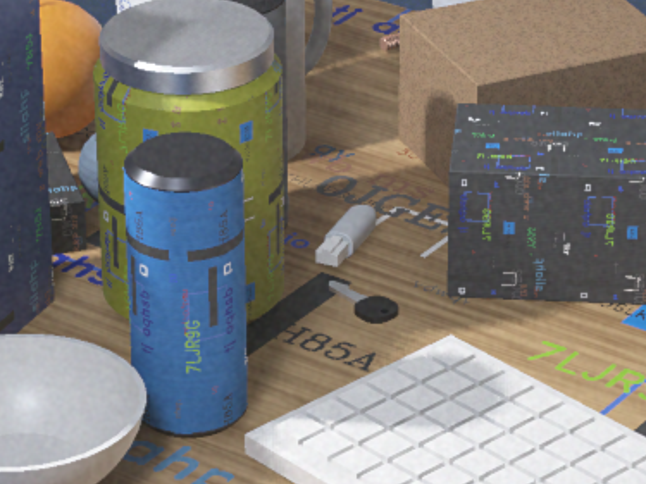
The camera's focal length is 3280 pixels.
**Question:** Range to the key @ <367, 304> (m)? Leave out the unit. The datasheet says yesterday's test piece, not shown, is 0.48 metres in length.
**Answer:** 1.6

